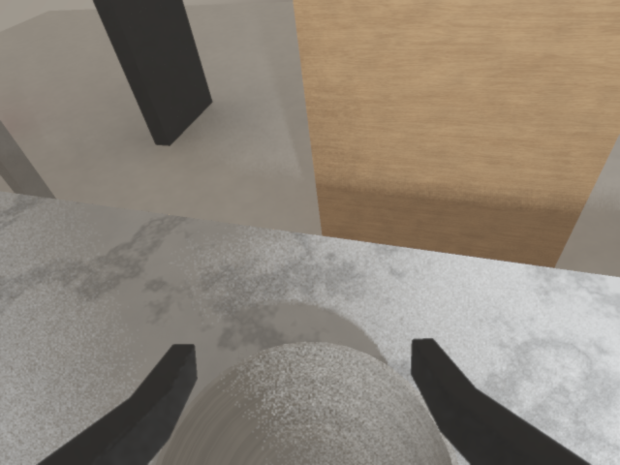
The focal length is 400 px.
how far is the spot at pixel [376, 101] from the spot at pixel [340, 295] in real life 823 mm
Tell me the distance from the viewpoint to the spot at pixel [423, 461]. 211 mm
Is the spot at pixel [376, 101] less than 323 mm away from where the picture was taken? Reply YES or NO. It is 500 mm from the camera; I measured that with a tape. NO
